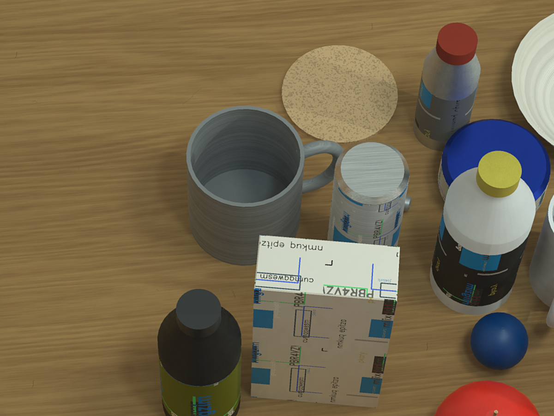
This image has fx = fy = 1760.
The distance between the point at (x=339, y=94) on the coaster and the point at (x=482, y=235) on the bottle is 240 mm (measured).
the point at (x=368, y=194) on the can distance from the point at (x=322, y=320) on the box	106 mm.
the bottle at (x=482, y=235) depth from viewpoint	1240 mm.
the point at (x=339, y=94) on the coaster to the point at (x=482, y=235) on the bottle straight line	240 mm.
